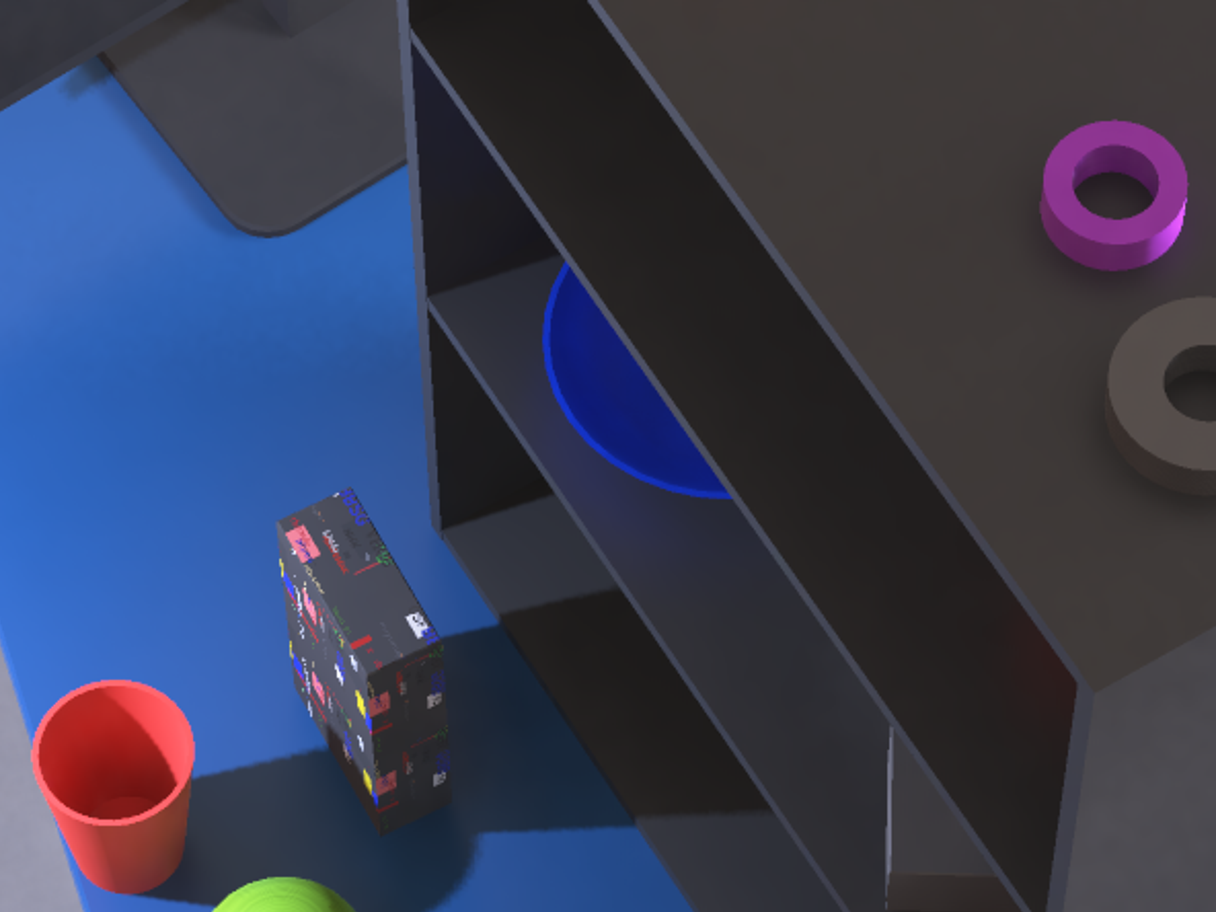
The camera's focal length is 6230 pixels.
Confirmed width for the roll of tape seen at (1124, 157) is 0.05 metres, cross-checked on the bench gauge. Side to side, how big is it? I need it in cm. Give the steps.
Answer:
True span = 5.0 cm (from the question)
No estimate is needed, so the answer is 5.0 cm.
